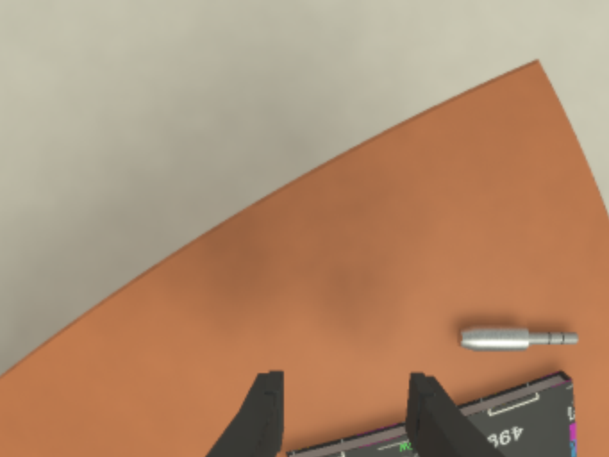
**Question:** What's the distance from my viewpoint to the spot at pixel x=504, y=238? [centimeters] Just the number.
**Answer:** 19.5

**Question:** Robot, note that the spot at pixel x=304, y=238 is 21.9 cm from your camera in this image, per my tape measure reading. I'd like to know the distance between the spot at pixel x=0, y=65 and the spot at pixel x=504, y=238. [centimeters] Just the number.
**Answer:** 120.4

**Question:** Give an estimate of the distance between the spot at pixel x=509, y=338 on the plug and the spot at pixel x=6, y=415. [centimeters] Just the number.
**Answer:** 30.9

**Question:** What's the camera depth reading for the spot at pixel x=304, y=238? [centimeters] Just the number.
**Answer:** 21.9

